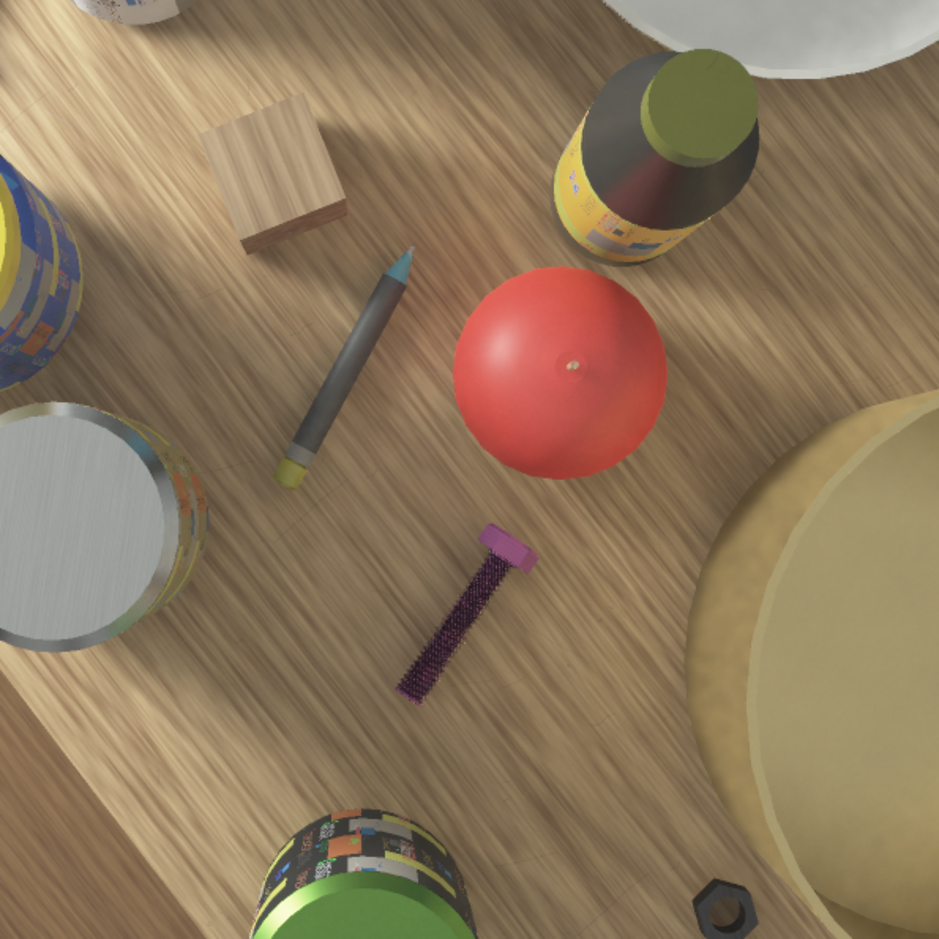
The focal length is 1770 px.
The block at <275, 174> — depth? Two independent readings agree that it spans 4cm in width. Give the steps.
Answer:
True size ≈ 4.0 cm (from the question)
Edge pixels: (221, 195), (327, 152)
Size in pixels = √((327 - 221)² + (195 - 152)²) = 114 px
Depth = focal length × true size / size in pixels = 1770 × 4.0 / 114 = 62.1 cm
